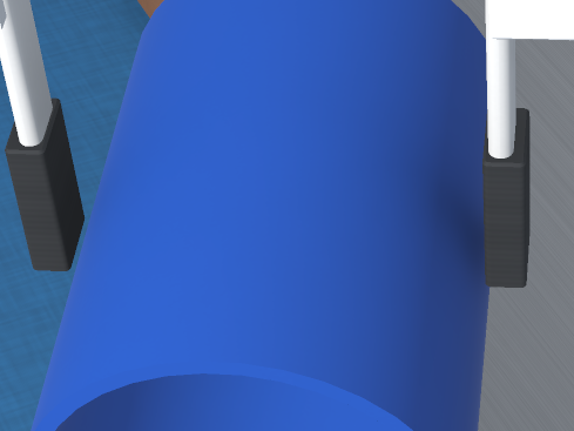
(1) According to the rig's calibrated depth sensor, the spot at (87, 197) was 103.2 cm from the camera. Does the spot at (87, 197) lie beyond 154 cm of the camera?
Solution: No
